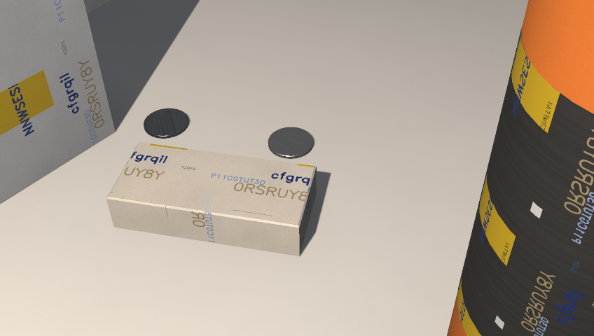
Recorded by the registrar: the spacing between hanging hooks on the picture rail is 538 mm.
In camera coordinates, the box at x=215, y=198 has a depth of 318 mm.
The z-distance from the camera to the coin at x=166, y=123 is 389 mm.
